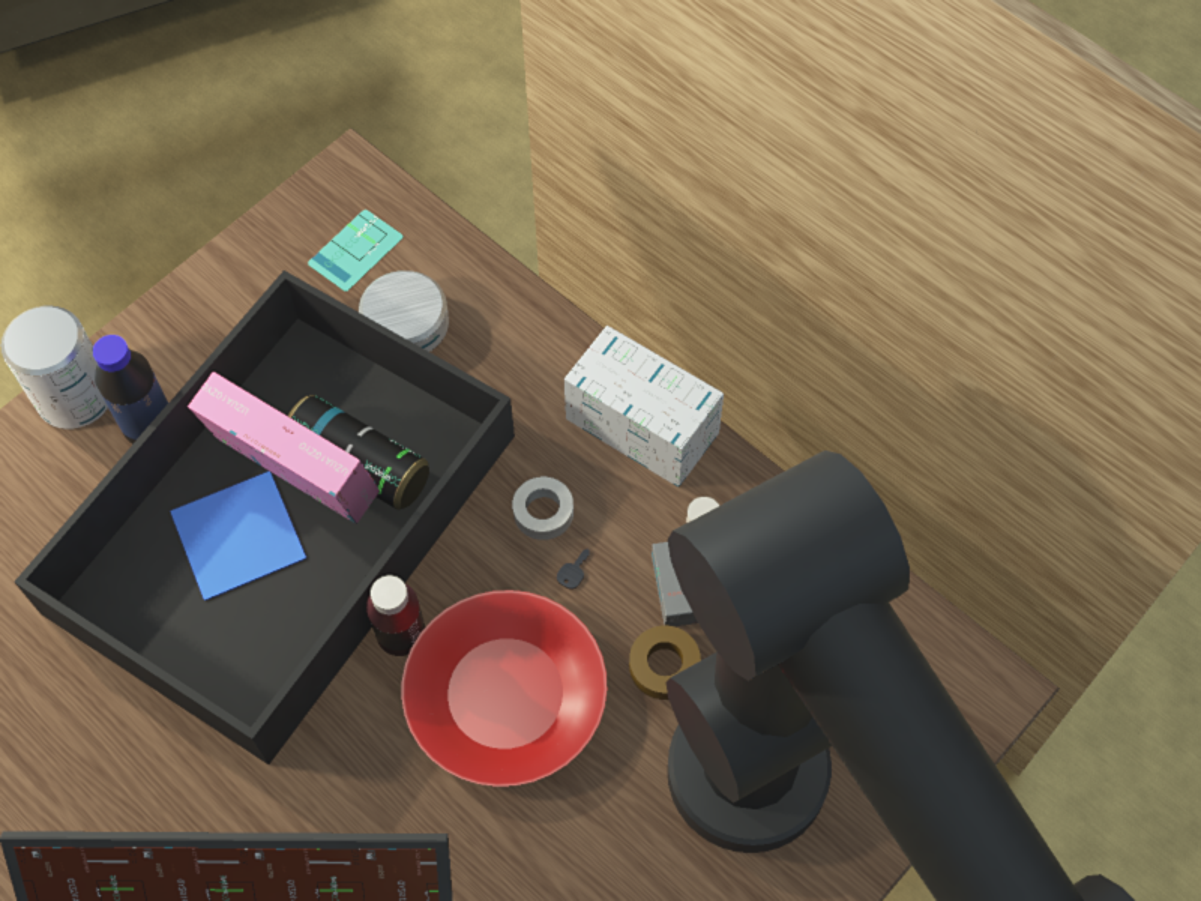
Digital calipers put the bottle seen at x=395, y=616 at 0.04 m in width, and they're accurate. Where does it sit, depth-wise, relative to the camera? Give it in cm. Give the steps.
Real size = 4.0 cm (your figure)
Edges: (371, 624), (420, 608)
Size in the image = sqrt((420 - 371)^2 + (624 - 608)^2) = 52 px
Focal length: about 1650 px
Distance from the camera = focal length * real size / size in the image = 1650 * 4.0 / 52 = 126.9 cm
